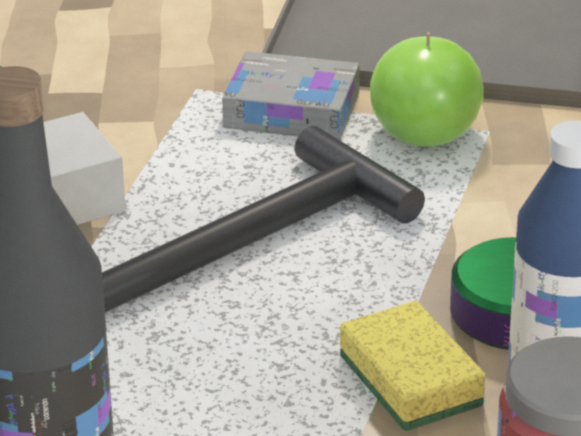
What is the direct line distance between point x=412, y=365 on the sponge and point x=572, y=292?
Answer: 12.2 centimetres
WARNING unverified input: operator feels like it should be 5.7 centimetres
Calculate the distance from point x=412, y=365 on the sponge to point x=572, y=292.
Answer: 12.2 centimetres
